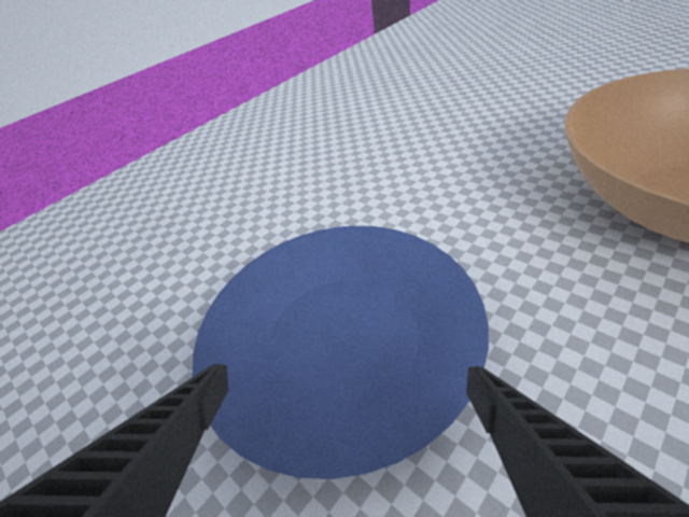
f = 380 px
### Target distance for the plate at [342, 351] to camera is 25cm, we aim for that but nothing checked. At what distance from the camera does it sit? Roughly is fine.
21cm

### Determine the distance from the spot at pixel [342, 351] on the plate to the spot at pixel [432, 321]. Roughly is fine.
5cm

